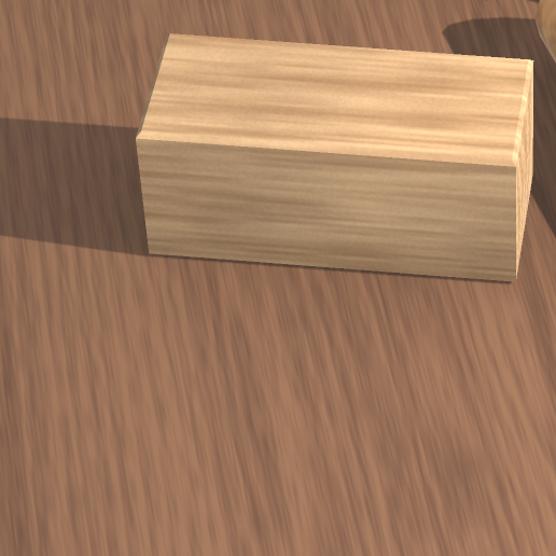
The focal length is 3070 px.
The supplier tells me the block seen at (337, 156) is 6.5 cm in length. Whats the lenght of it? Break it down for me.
True span = 6.5 cm (given)
Answer: 6.5 cm
